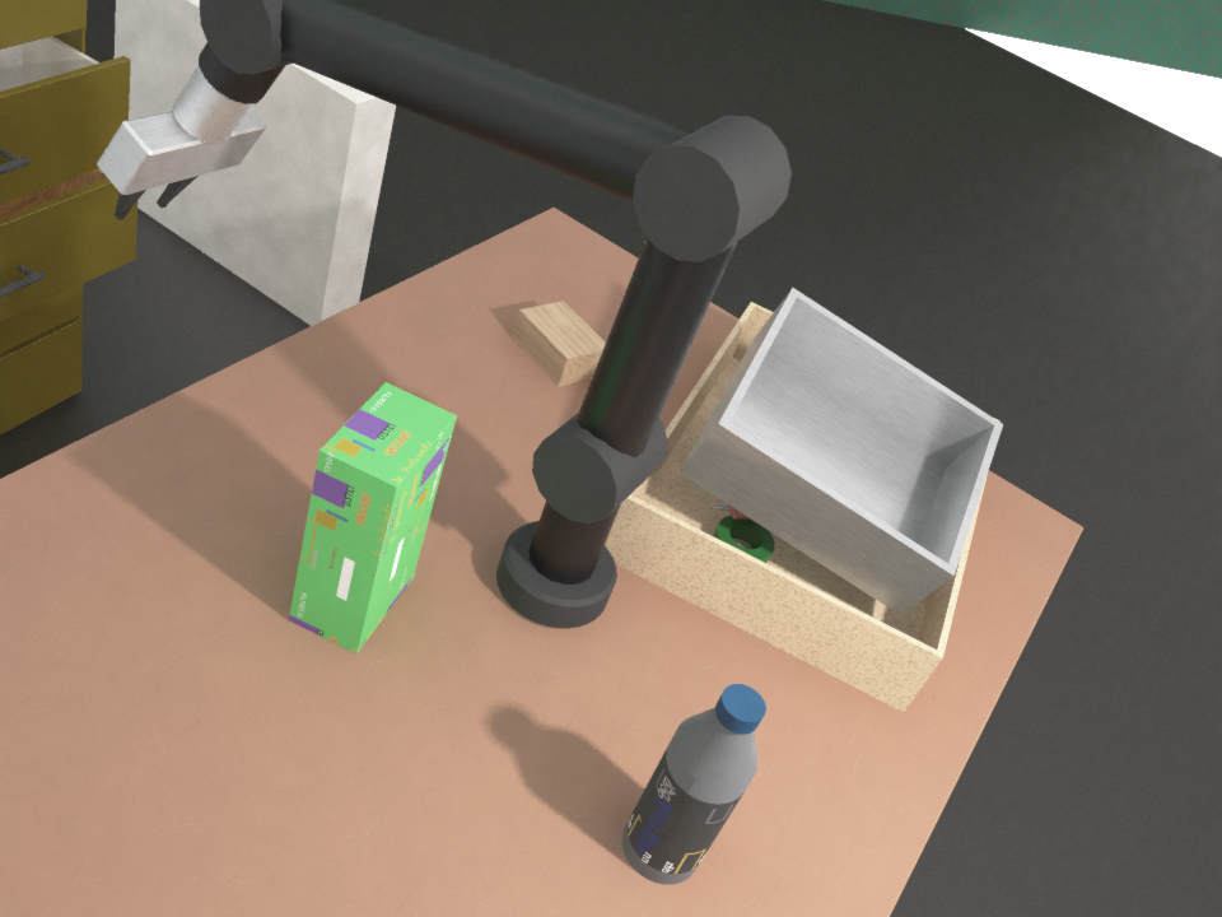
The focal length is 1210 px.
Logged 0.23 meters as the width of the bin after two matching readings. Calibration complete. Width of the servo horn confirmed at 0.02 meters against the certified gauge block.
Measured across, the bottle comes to 0.05 meters.
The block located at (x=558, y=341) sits 1.18 meters from the camera.
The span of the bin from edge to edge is 0.23 meters.
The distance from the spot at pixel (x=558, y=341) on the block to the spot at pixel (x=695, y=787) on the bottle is 0.55 meters.
